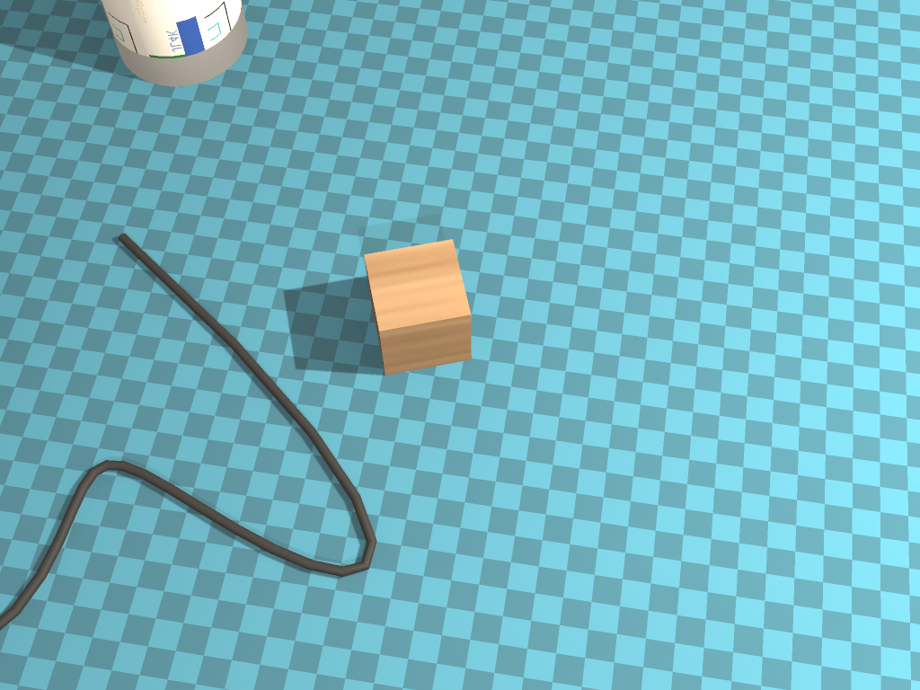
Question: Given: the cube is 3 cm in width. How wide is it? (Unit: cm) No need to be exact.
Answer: 3

